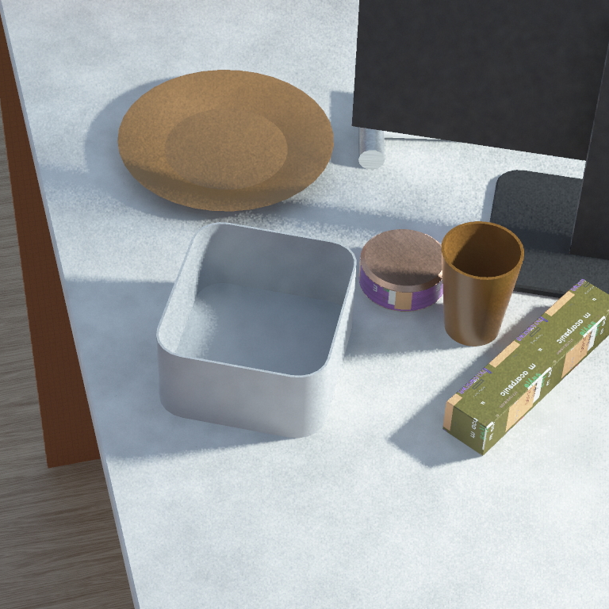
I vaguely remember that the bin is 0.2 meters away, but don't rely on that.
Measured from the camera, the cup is 1.56 meters away.
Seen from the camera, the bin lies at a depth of 1.62 meters.
